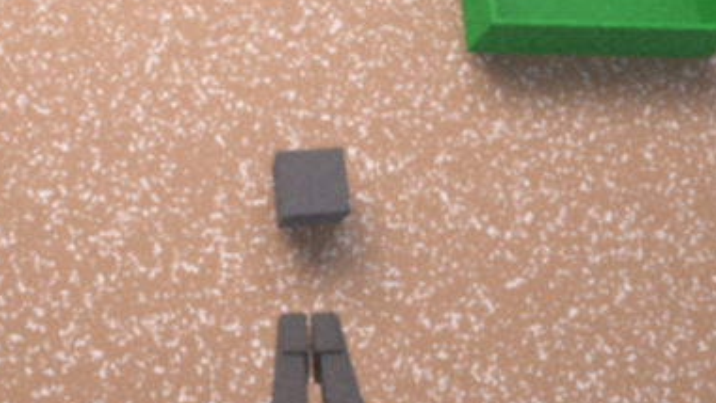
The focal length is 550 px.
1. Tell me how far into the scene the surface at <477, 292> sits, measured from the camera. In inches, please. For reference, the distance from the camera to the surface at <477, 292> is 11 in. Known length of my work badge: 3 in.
Based on your figure, 11 in.
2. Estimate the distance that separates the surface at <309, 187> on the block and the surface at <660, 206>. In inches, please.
7 in
